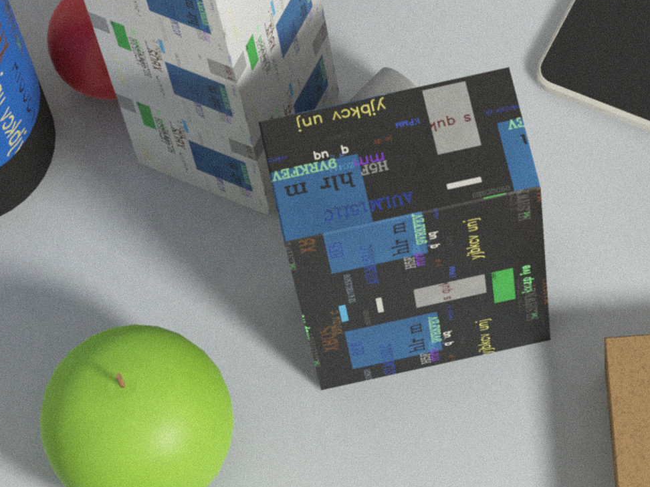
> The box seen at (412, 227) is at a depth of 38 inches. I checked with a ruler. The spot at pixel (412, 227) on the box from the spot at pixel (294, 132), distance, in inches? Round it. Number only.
2
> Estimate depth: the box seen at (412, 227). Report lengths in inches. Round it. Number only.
38
